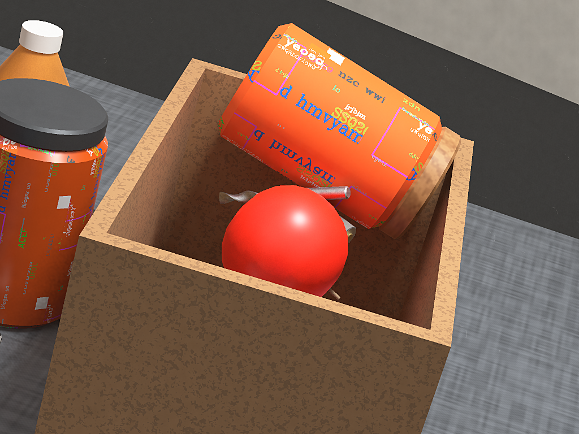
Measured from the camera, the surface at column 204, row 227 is 116 cm away.
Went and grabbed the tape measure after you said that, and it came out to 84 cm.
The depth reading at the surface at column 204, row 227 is 84 cm.
